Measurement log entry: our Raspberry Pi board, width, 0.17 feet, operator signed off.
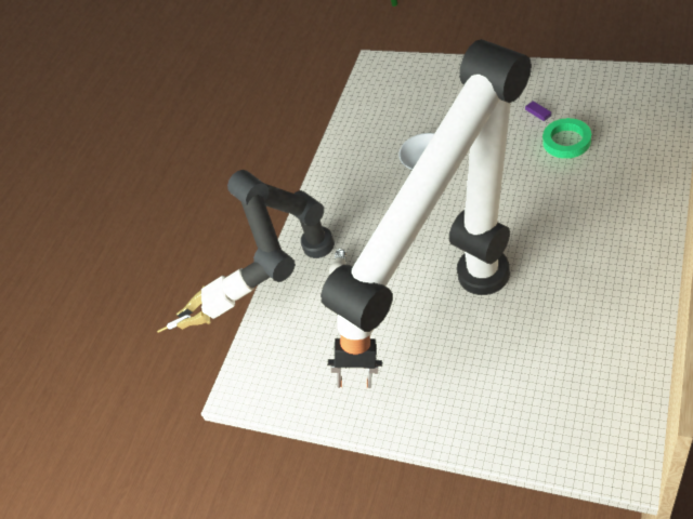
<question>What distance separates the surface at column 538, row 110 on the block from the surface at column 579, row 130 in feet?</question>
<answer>0.4</answer>
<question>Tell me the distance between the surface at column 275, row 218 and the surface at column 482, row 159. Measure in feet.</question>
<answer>5.2</answer>
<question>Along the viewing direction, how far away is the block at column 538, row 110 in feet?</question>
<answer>6.9</answer>
